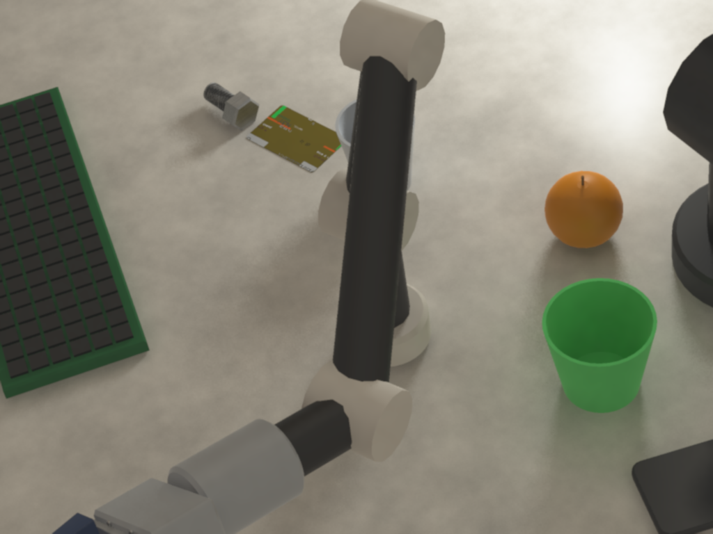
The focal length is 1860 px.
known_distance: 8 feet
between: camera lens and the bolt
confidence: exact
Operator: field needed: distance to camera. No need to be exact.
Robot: 8 feet
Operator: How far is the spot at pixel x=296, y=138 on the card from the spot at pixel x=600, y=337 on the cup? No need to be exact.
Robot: 2 feet
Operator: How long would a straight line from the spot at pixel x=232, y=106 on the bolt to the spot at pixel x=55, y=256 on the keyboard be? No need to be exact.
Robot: 1 foot
